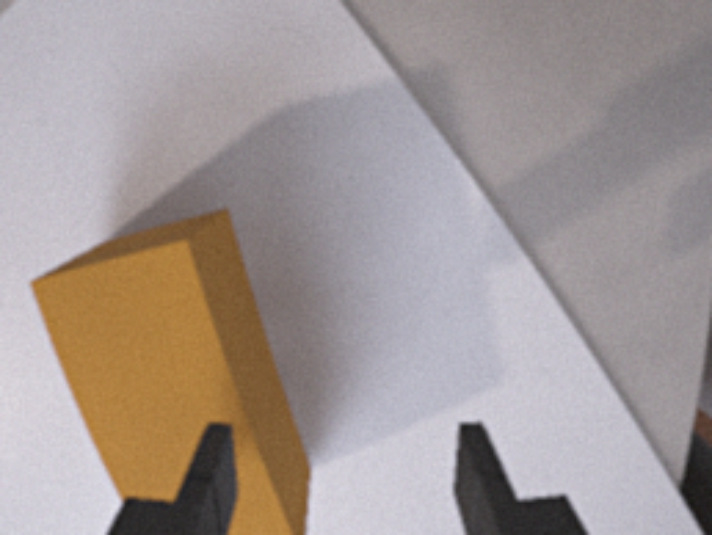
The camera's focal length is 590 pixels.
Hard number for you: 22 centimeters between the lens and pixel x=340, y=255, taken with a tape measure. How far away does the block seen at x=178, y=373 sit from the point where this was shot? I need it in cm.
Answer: Relative to the camera, the block seen at x=178, y=373 sits at a depth of 16.6 centimeters.
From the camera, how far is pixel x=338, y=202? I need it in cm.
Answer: Along the camera's viewing axis, pixel x=338, y=202 is 21.5 centimeters out.
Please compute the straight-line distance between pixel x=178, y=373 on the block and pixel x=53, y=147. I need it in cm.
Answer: A string stretched from pixel x=178, y=373 on the block to pixel x=53, y=147 would measure 11 centimeters.
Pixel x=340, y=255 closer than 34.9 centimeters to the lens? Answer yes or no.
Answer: Yes
